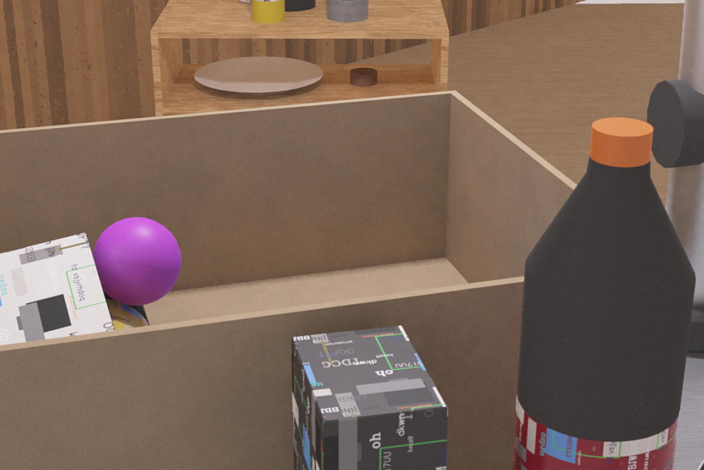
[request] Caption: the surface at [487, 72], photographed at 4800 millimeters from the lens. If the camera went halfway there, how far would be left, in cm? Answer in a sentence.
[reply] Going by the figure you gave, it's 240 cm.
